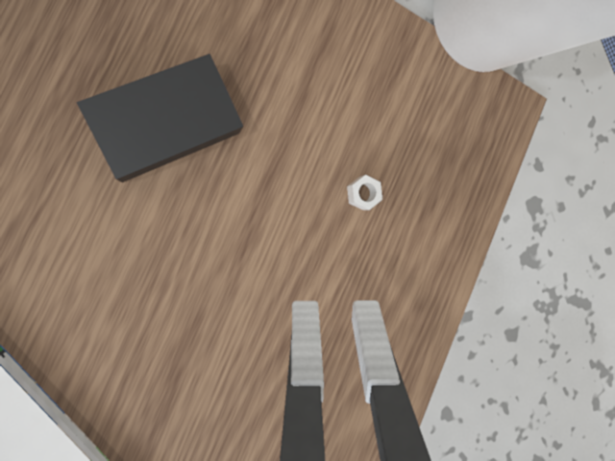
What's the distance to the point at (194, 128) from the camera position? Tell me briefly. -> Around 15.5 cm.
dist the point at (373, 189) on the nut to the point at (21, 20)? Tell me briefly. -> 14.6 cm or so.
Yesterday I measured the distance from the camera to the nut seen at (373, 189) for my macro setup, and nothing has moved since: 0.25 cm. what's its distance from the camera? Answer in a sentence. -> That 0.25 cm doesn't fit this picture. I'd estimate 18.6 cm.
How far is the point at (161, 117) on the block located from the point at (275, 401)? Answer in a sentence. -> The distance is about 12.2 cm.
